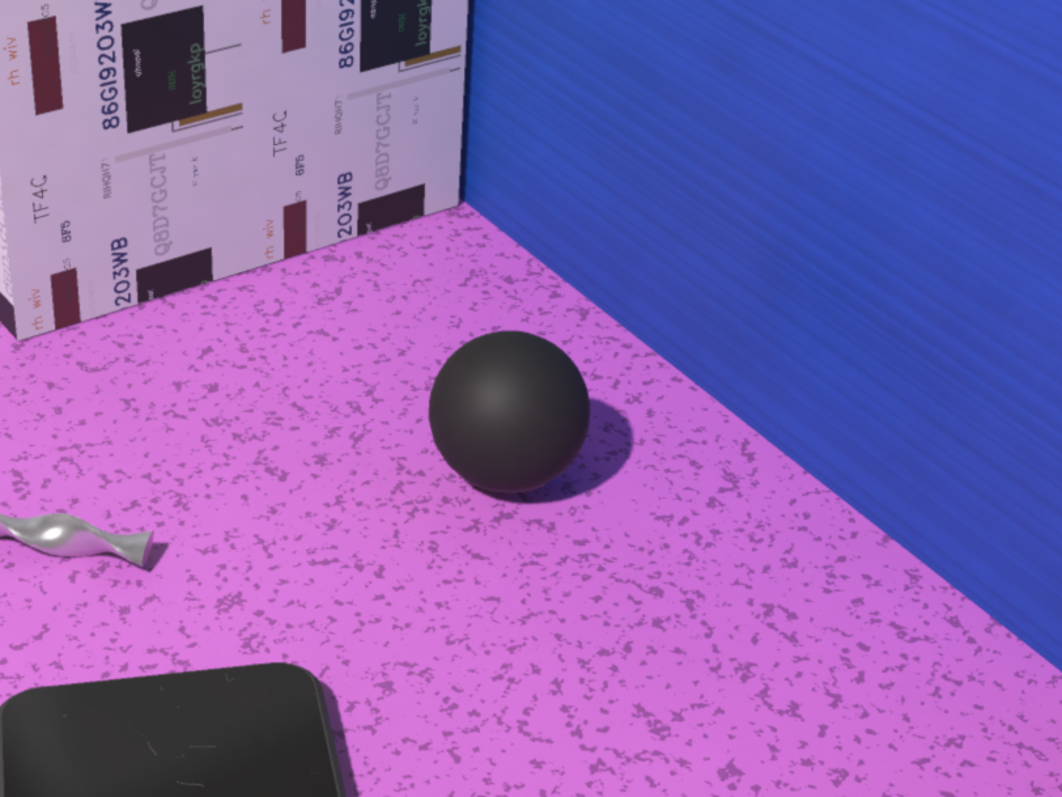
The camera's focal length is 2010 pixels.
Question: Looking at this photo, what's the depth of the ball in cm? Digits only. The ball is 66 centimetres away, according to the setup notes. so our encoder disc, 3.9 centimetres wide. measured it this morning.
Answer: 66

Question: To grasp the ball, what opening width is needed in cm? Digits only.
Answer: 5.4

